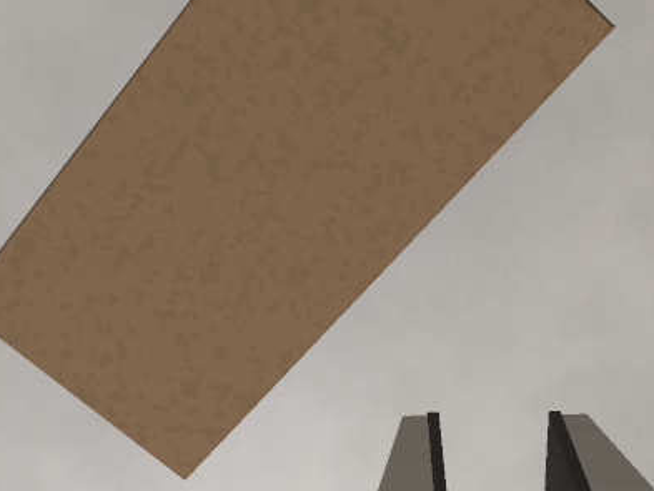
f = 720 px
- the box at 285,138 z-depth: 17.6 centimetres
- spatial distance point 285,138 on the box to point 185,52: 3.1 centimetres
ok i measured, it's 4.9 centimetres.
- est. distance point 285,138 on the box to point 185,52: 4.9 centimetres
